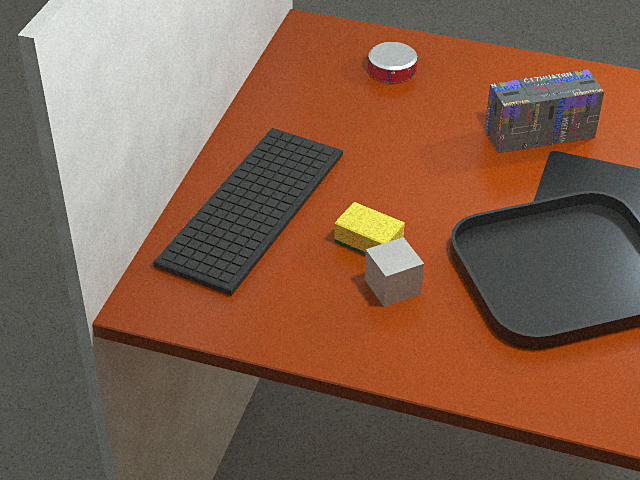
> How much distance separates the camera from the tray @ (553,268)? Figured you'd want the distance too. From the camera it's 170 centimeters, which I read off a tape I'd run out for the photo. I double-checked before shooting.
170 centimeters
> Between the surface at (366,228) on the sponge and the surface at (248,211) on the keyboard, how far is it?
19 centimeters
